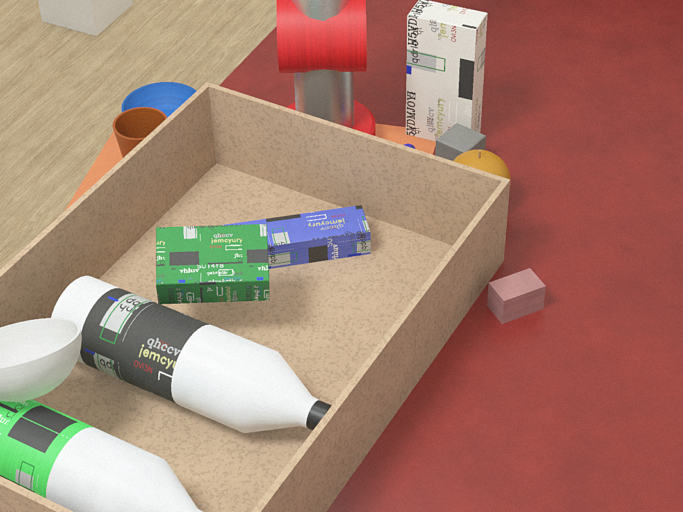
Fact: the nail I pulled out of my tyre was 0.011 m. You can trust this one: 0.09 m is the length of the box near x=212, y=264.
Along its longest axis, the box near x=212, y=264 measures 0.09 m.
